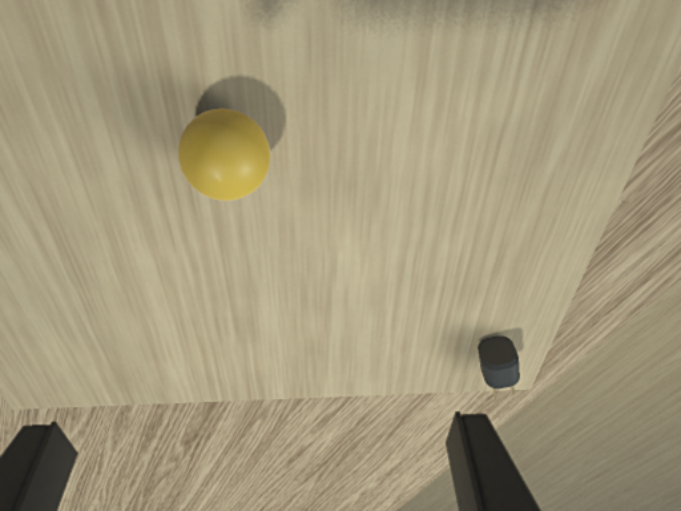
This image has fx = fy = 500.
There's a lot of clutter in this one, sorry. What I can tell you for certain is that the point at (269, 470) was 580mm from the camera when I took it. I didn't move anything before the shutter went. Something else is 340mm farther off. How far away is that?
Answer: 920mm
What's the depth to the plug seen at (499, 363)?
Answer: 419mm
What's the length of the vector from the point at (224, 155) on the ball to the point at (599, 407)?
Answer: 2889mm
